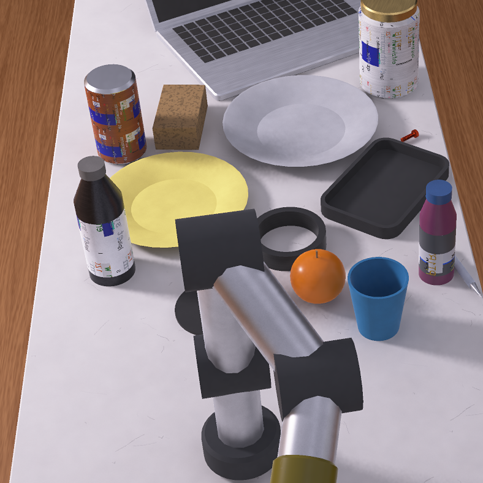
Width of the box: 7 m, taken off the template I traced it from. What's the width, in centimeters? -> It looks closer to 7 centimetres, so I'd double-check that 7 m.
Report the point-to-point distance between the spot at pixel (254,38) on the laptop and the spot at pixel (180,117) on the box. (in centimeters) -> ~25 centimetres
